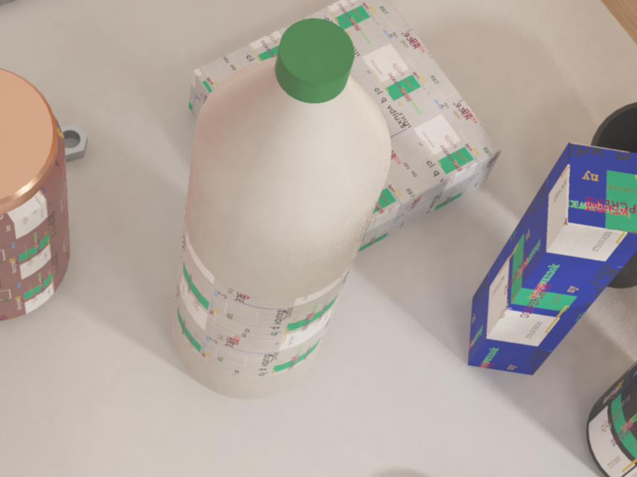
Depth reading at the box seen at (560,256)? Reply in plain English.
Approximately 71.3 centimeters.
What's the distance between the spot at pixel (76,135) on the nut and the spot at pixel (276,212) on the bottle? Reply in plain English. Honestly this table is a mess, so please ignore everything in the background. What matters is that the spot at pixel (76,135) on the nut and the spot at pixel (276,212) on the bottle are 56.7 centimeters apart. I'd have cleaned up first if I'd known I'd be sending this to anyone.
You said it's 56.7 centimeters.
